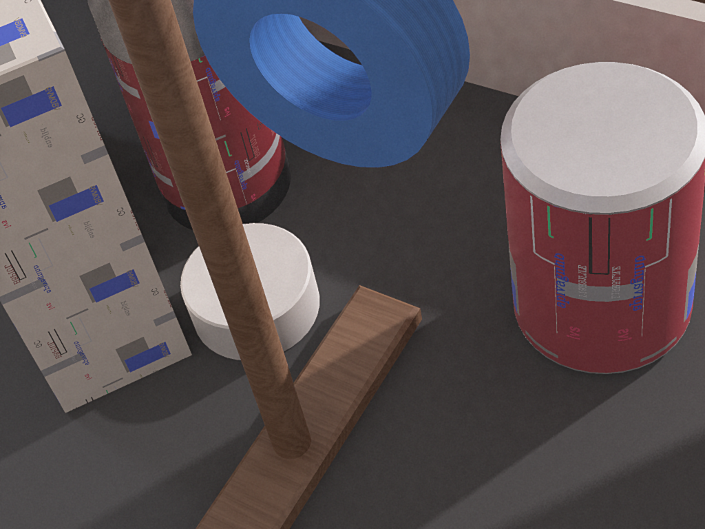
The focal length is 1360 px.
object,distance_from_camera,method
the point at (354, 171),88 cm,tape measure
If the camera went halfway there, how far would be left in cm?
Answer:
44 cm
